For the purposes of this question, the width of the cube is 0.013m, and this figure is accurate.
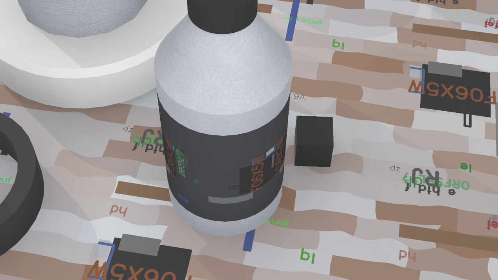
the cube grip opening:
0.013m
